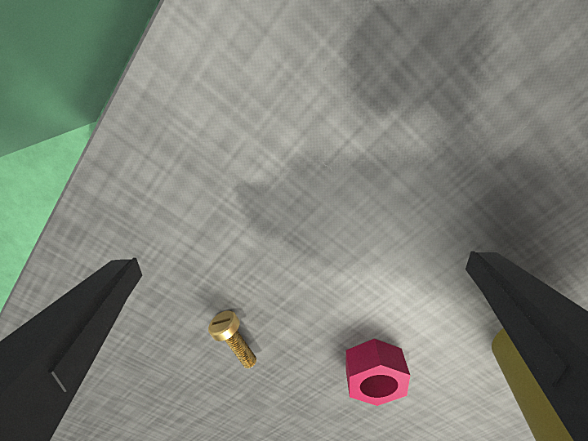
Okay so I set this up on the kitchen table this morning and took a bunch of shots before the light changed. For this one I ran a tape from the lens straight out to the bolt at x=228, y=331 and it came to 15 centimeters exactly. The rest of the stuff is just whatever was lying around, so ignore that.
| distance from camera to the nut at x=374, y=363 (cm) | 16 |
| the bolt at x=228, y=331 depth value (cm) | 15 |
